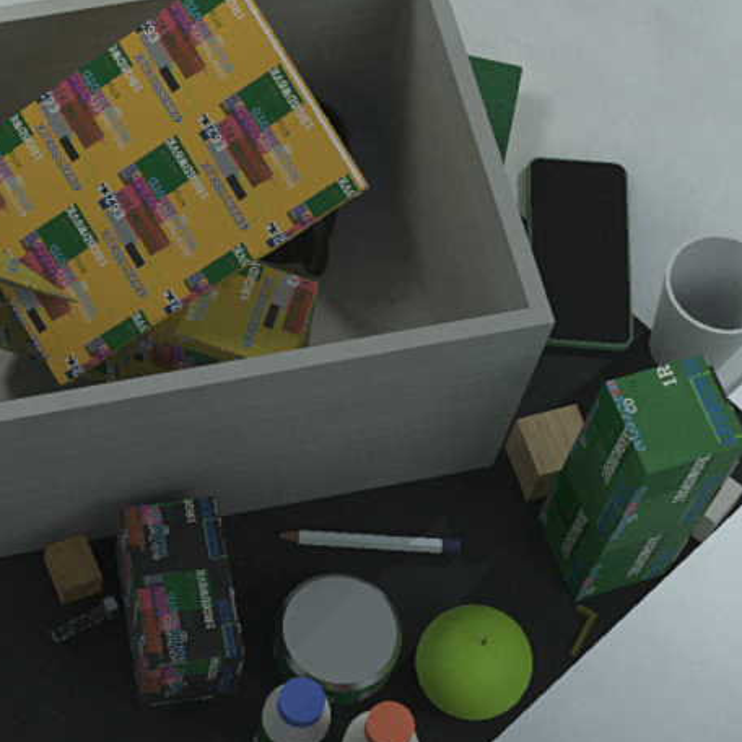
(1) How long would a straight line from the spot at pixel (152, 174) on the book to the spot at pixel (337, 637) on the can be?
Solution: The vector from the spot at pixel (152, 174) on the book to the spot at pixel (337, 637) on the can has a length of 0.34 m.
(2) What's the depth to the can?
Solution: Along the camera's viewing axis, the can is 1.7 m out.
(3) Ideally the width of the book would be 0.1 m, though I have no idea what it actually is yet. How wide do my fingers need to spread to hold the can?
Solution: The span of the can from edge to edge is 0.08 m.
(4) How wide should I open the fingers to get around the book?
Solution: The book has a width of 0.22 m.
